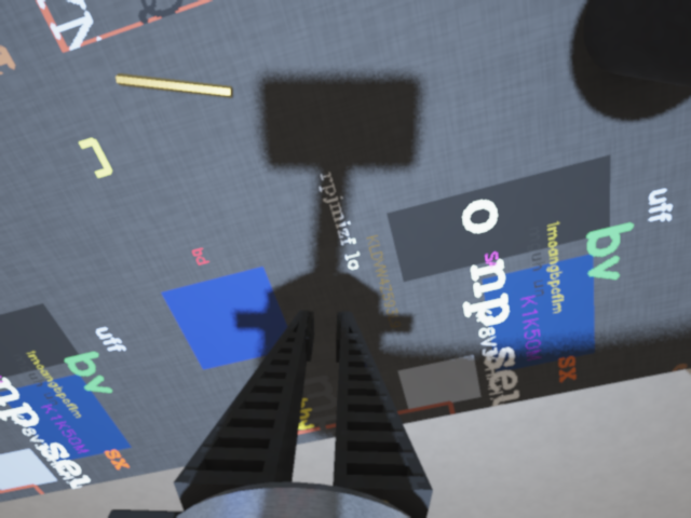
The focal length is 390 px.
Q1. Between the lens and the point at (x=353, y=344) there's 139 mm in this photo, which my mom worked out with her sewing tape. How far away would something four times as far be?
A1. 556 mm

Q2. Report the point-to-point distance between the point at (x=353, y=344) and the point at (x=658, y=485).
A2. Roughly 2275 mm

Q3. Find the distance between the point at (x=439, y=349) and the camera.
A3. Roughly 239 mm

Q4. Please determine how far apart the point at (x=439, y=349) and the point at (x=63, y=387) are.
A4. Roughly 247 mm

